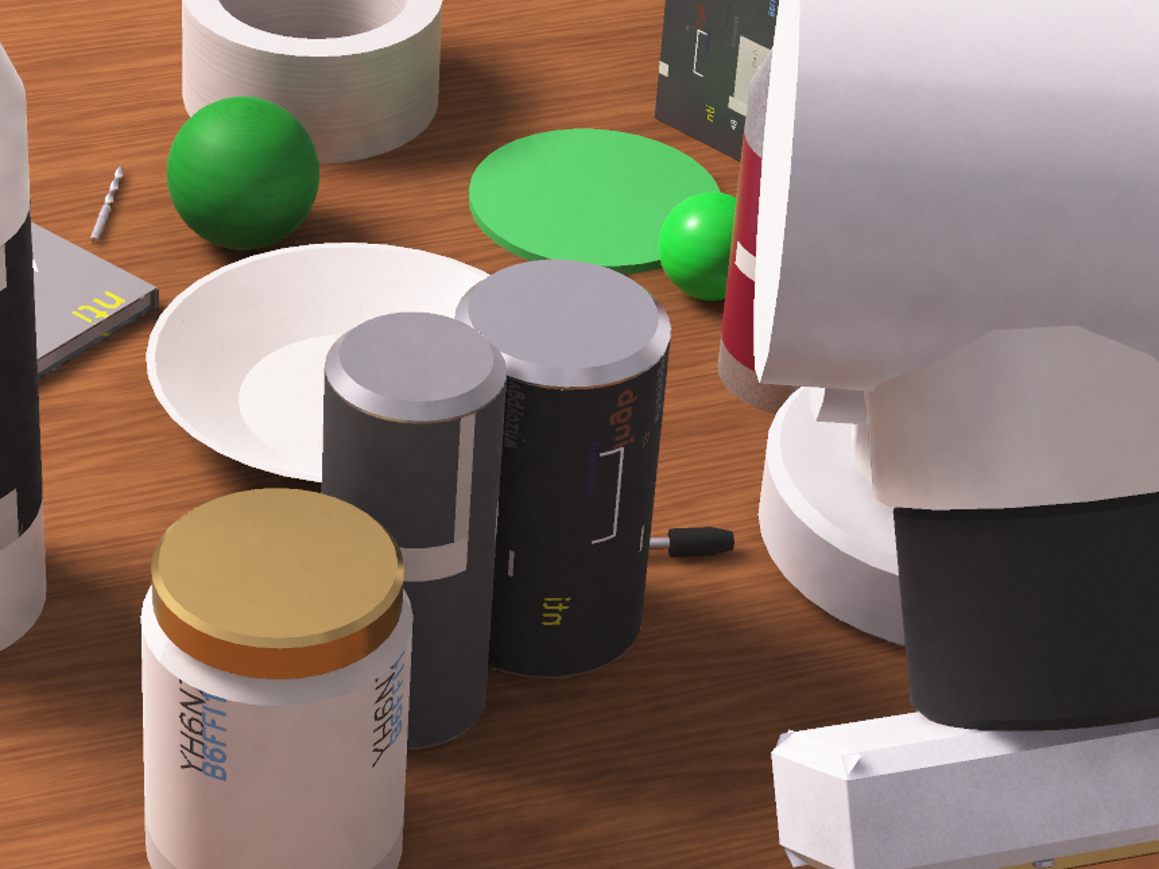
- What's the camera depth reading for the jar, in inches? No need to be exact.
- 36 inches.
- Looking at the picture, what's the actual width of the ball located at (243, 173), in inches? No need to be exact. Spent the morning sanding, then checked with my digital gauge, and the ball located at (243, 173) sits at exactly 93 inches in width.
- That 93 inches doesn't fit this picture. I'd estimate 2 inches.
